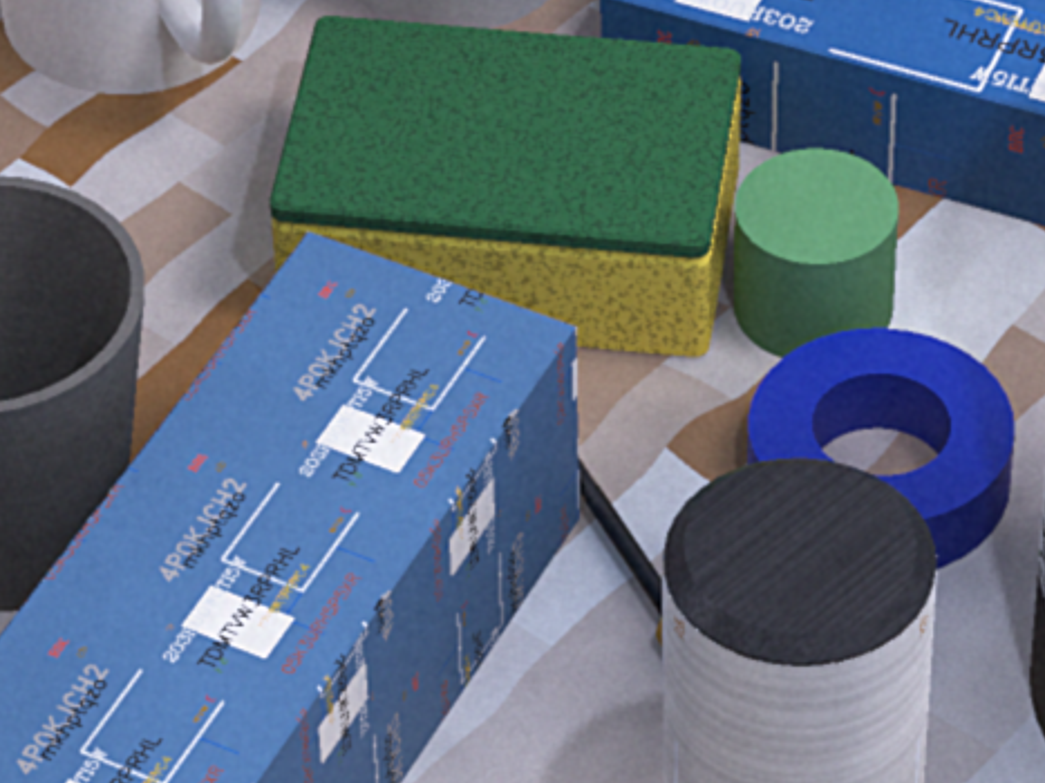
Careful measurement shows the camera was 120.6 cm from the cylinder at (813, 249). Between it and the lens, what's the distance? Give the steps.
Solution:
Depth = 120.6 cm (given)
So the depth is 120.6 cm.
